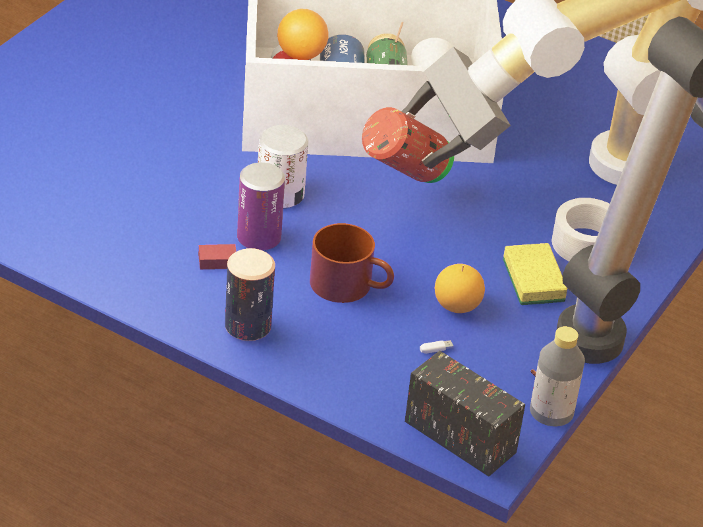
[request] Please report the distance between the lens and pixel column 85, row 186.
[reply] 2.98 m
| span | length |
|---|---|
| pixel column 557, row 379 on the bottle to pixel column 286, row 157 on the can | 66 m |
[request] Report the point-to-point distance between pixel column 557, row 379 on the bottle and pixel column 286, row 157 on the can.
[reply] It looks closer to 0.57 m, so I'd double-check that 66 m.
